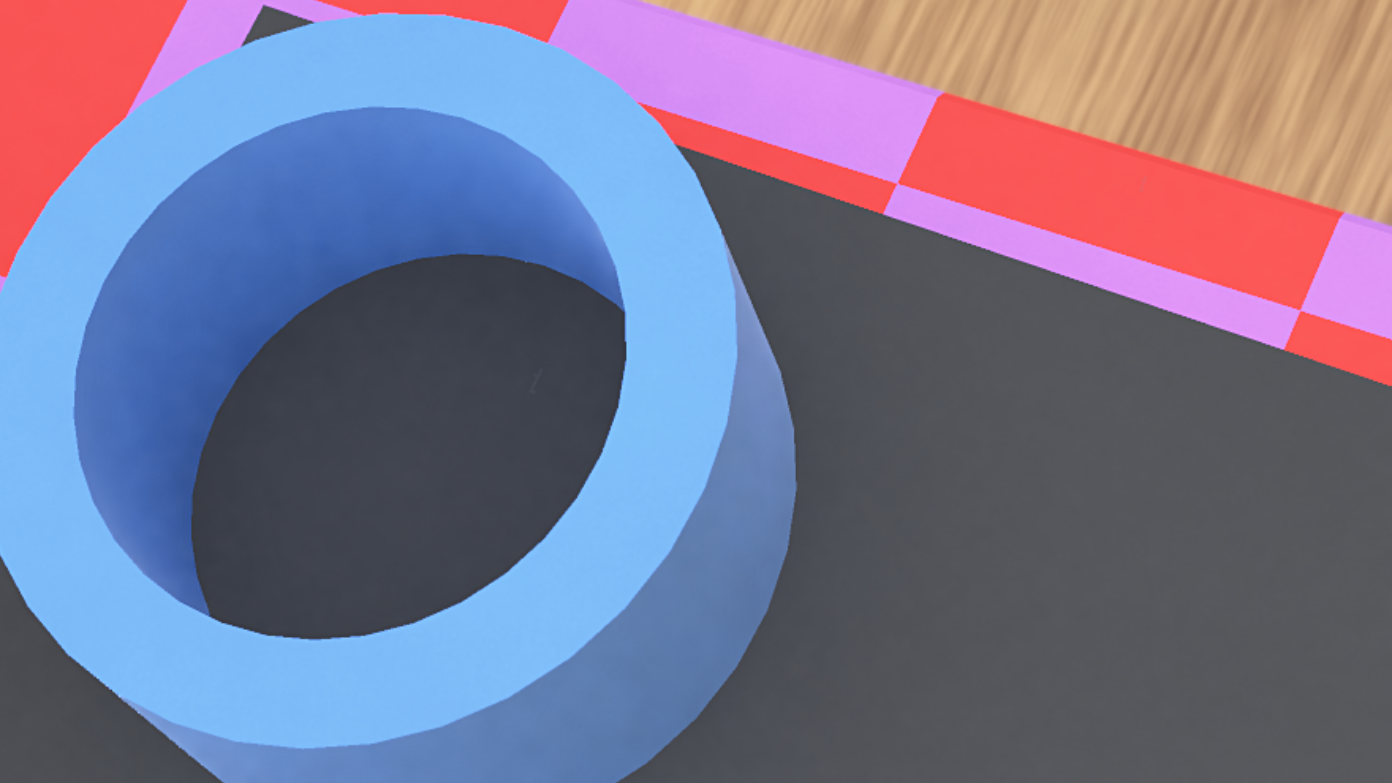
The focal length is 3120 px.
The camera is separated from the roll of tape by 45 centimetres.
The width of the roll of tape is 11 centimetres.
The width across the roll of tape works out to 11 centimetres.
